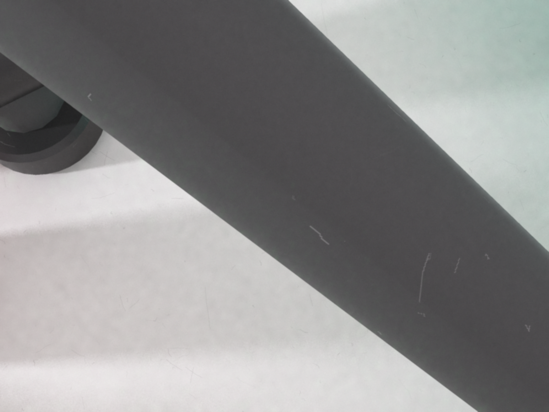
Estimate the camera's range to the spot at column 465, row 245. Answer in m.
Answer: 0.151
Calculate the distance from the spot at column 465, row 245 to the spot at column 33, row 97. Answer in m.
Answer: 0.284
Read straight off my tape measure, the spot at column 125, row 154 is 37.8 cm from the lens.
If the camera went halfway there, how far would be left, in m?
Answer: 0.189
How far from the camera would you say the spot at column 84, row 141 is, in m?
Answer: 0.361
